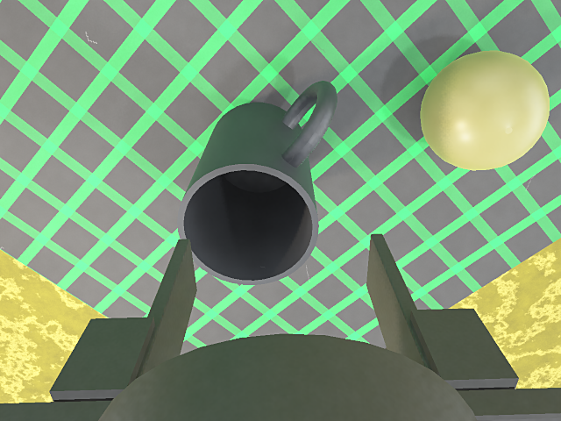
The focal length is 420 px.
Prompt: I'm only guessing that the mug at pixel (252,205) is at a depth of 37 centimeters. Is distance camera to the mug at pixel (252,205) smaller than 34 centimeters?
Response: Yes

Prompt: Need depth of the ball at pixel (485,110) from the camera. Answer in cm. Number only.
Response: 21.1

